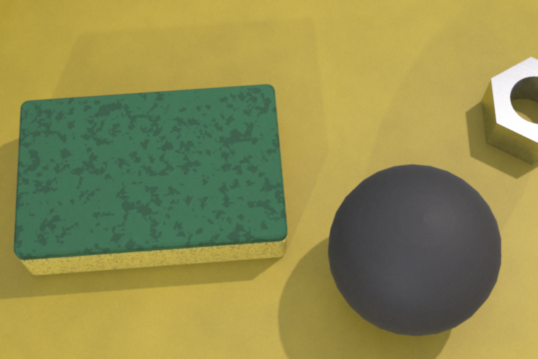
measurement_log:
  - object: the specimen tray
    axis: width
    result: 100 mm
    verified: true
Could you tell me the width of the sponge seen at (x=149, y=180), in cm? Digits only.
7.5
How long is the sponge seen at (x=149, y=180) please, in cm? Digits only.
11
